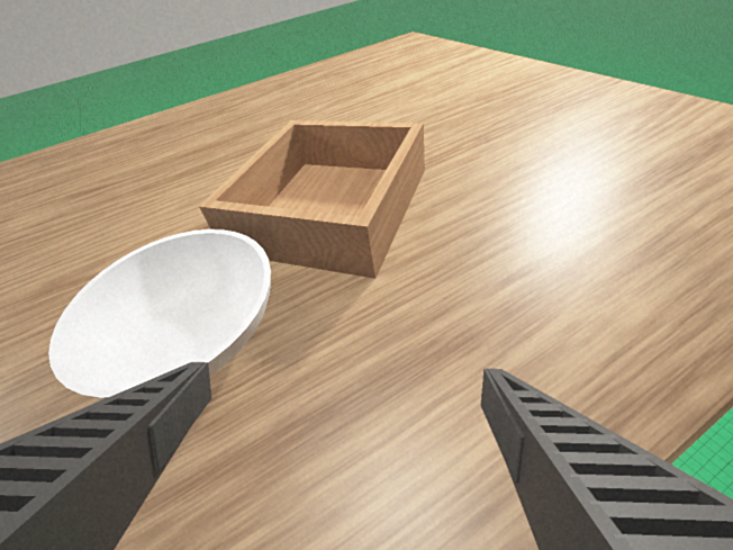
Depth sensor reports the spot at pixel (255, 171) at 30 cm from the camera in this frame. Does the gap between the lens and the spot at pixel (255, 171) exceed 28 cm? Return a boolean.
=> True
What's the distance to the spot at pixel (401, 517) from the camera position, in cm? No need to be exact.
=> 16
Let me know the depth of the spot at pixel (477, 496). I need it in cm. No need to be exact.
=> 16
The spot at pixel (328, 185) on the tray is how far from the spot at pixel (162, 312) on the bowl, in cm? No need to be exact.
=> 17
